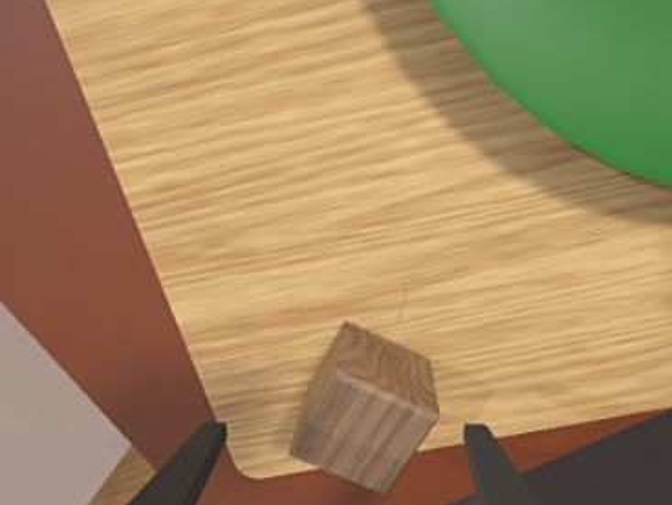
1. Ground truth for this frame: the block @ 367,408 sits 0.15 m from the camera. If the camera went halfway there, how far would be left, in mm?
75 mm.
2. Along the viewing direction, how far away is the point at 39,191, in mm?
180 mm.
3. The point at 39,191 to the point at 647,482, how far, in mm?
702 mm.
